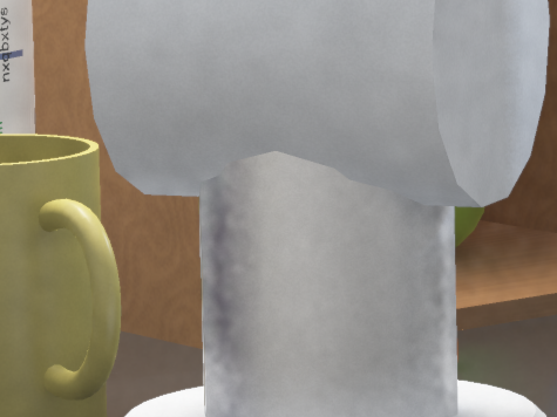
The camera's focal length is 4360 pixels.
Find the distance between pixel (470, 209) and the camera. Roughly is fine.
About 1.8 m

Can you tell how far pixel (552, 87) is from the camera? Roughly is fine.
About 1.9 m

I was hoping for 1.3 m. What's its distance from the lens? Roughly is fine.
About 1.9 m

